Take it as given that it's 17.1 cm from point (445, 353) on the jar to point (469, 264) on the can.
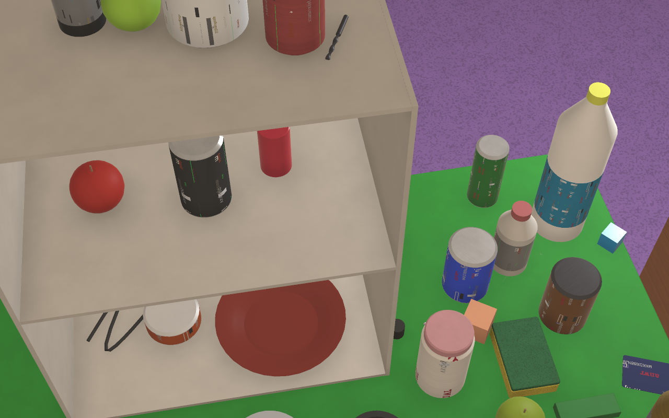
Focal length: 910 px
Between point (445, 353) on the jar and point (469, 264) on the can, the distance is 17.1 cm.
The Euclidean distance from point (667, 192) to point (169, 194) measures 177 cm.
